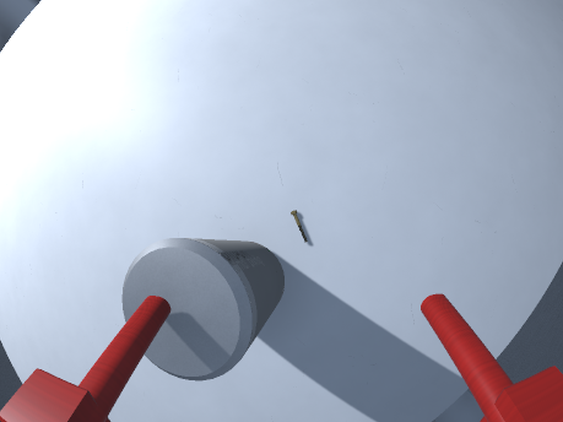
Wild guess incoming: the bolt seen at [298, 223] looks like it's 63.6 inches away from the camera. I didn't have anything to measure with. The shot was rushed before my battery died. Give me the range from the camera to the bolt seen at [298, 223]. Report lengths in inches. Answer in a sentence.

It's roughly 8.6 inches from the lens.

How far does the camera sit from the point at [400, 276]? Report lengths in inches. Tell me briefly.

8.1 inches or so.

